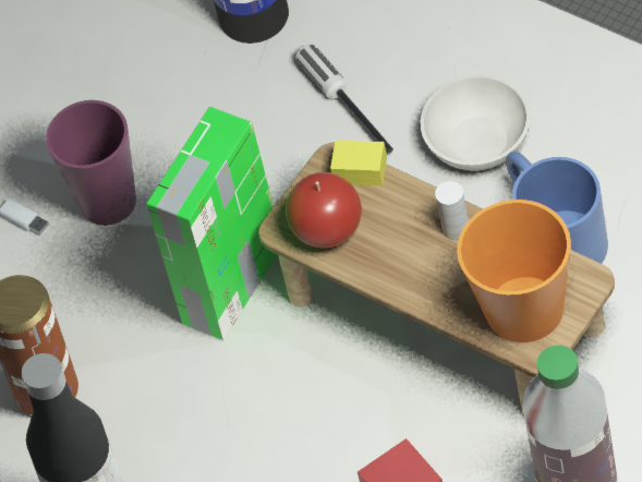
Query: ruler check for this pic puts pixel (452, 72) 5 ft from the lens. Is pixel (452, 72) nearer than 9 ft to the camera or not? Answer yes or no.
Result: yes
